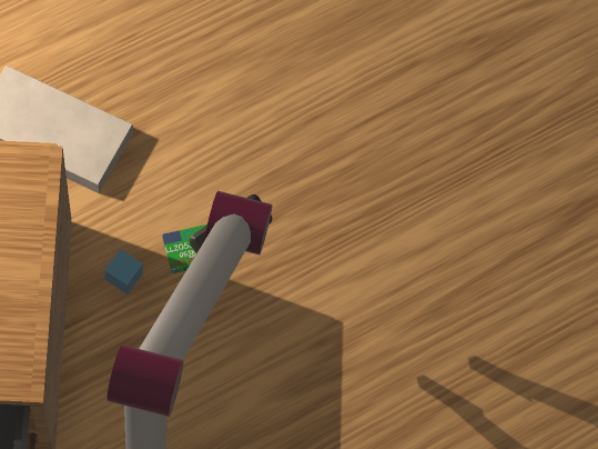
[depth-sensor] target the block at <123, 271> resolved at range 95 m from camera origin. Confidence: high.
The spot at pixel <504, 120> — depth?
around 2.55 m
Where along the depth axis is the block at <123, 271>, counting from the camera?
About 2.41 m, going by the photo. Is 95 m a typo?
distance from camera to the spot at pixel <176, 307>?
around 1.84 m
